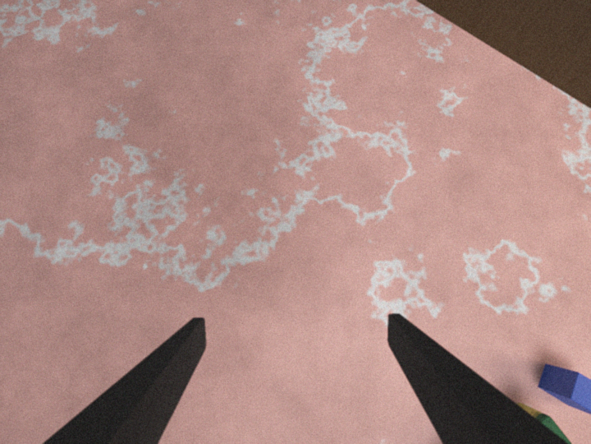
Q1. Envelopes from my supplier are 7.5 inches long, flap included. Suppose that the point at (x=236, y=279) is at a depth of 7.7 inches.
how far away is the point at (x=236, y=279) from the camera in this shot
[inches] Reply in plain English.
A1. It's 7.7 inches.

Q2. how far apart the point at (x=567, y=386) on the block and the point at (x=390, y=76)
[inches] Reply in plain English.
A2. I get 10.2 inches.

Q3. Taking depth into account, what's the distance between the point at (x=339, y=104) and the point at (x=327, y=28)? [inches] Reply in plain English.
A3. 3.5 inches

